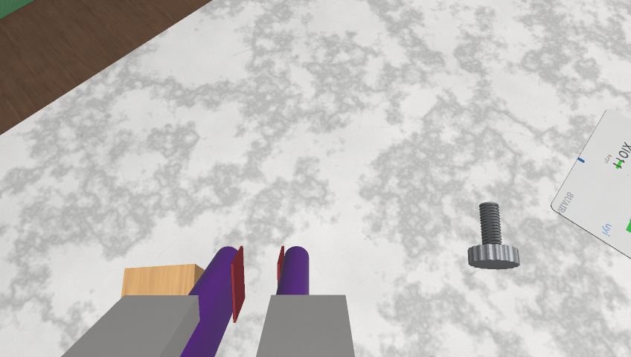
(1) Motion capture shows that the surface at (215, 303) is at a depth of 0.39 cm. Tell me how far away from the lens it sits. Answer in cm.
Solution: I think there's been a mix-up: it looks like 11.9 cm, not 0.39 cm.
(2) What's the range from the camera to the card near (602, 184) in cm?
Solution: Depth: 22.6 cm.
